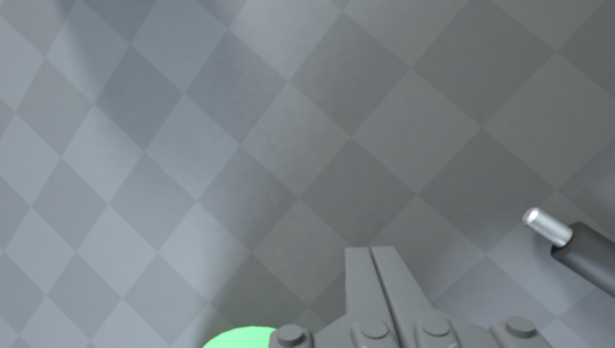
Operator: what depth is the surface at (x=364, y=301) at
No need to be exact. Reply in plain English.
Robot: Approximately 9 cm.
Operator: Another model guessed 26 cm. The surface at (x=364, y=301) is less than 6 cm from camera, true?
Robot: no
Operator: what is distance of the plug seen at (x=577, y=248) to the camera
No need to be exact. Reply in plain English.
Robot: About 10 cm from the camera.
